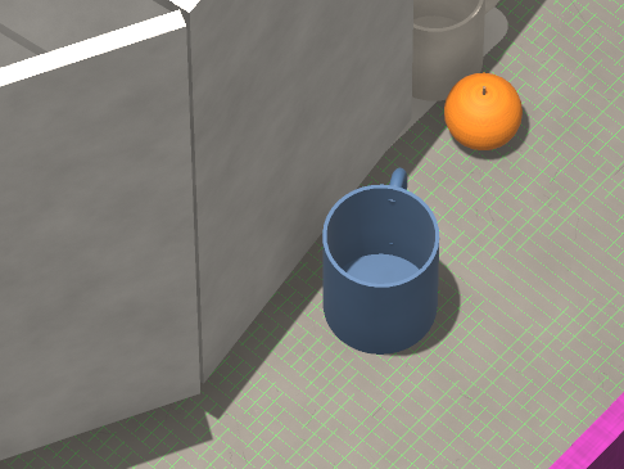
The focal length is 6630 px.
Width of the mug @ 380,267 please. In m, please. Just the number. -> 0.09
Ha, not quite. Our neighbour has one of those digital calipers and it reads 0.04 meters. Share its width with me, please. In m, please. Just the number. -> 0.04
